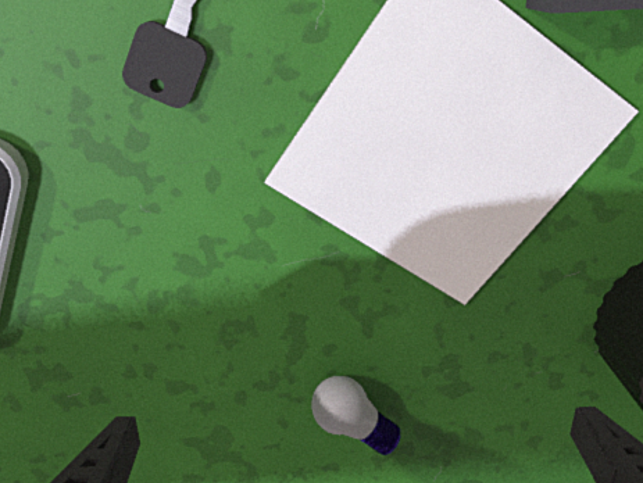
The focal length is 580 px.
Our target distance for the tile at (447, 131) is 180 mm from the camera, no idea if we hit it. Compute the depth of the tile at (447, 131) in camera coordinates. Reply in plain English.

It's 167 mm away.

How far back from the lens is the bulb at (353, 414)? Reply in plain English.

193 mm or so.

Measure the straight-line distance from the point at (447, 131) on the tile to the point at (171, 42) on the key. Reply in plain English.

81 mm

